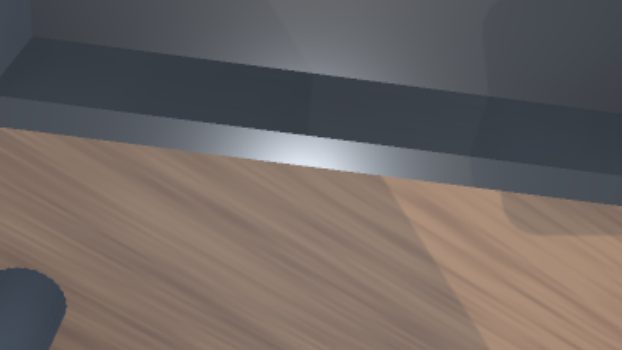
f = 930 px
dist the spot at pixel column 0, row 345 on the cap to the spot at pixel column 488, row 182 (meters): 0.1
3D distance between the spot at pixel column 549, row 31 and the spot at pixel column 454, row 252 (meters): 0.05
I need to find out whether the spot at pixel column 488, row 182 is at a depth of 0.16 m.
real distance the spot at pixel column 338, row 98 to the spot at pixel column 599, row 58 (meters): 0.05
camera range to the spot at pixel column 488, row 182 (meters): 0.15
